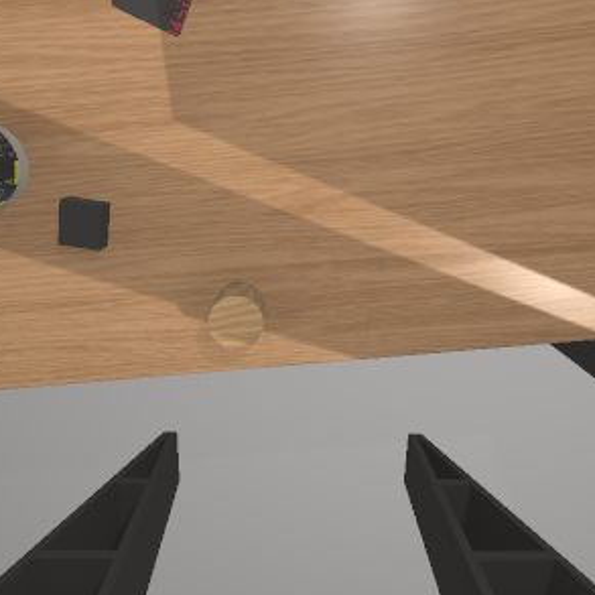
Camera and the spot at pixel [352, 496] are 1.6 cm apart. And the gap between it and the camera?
That 1.6 cm doesn't fit this picture. I'd estimate 1.637 meters.
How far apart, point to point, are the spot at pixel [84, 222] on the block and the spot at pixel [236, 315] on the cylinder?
Roughly 0.142 meters.
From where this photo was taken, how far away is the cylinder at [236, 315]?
Around 0.4 meters.
